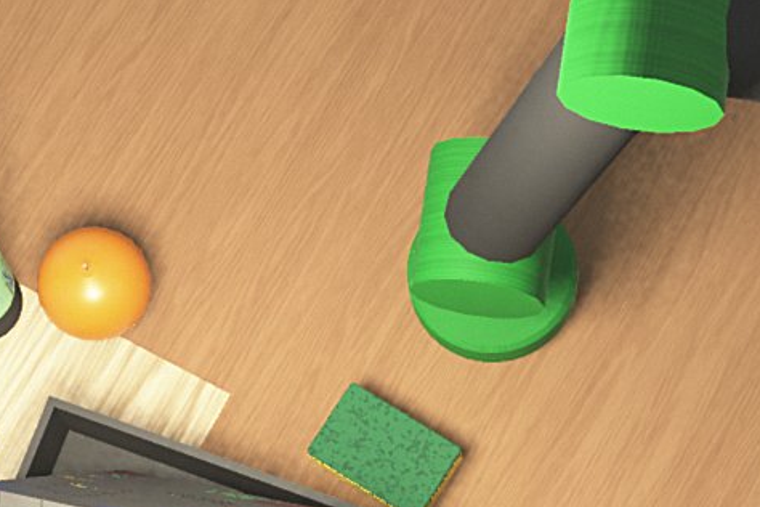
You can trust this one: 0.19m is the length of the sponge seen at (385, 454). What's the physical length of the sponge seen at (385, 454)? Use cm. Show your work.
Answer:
True size ≈ 19.0 cm (given)
There's nothing to calculate: the length is 19.0 cm.
